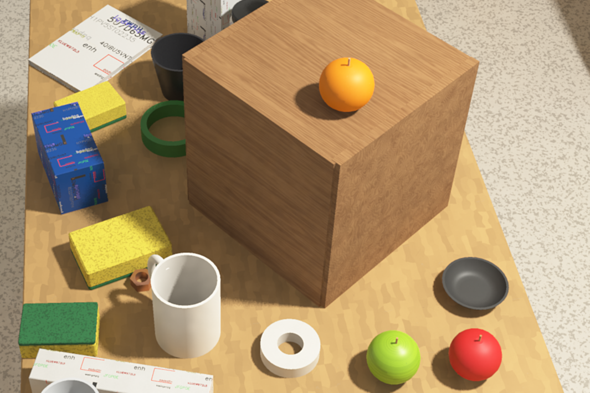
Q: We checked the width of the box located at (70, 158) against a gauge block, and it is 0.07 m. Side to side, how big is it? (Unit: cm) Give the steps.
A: Real span: about 7.0 cm, as given
So the width is 7.0 cm.
